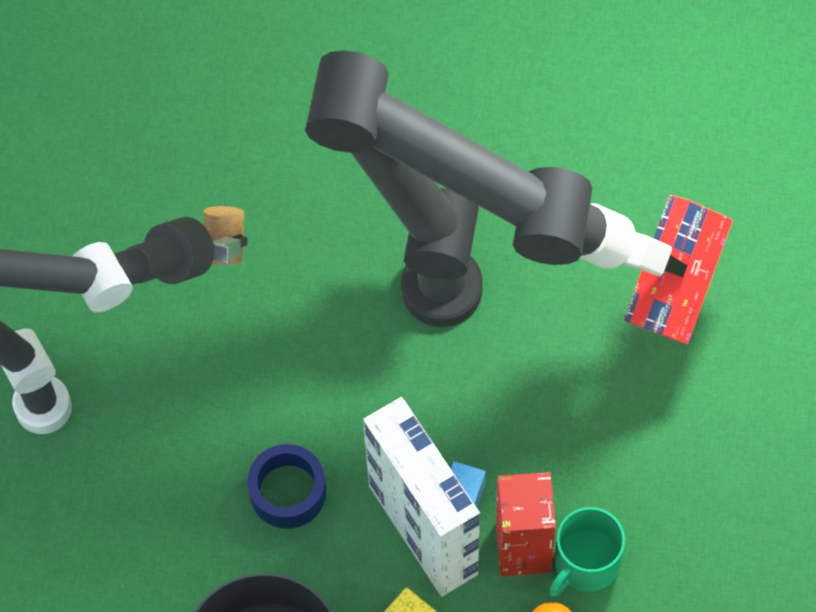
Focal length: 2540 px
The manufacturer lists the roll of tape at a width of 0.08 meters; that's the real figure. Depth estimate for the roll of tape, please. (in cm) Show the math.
Real size ≈ 8.0 cm (your figure)
Endpoints: (250, 494), (324, 478)
Size in pixels = √((324 − 250)² + (494 − 478)²) = 76 px
Distance = focal length × real size ÷ size in pixels = 2540 × 8.0 ÷ 76 = 267.4 cm
